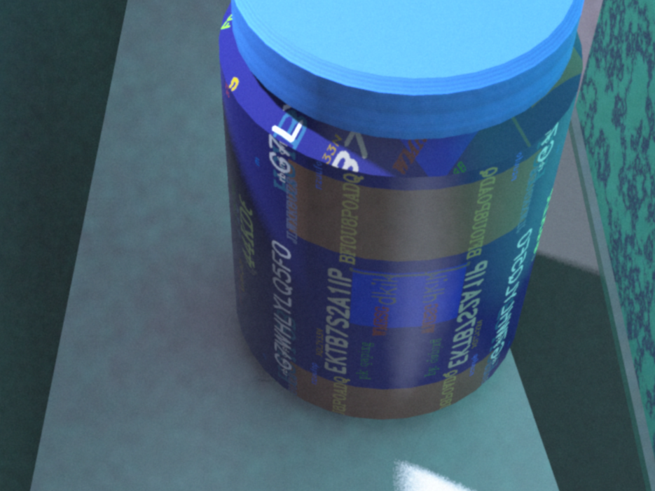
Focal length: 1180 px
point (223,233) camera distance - 32.4 cm
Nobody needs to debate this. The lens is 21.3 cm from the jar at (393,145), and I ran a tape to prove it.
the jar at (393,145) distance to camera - 21.3 cm
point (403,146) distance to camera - 21.3 cm
